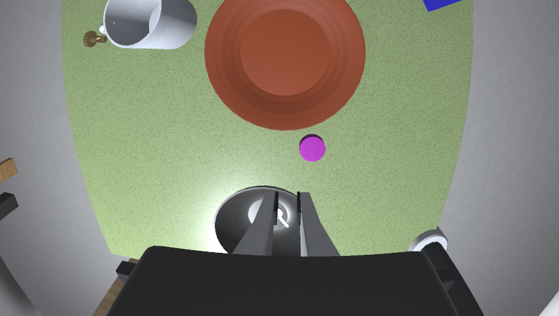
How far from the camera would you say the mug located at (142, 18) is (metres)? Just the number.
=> 0.296
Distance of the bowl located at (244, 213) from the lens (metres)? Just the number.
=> 0.431
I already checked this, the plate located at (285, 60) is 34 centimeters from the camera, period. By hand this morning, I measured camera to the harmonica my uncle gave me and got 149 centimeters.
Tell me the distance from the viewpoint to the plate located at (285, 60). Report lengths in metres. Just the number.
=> 0.34
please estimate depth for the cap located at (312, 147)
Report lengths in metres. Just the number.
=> 0.373
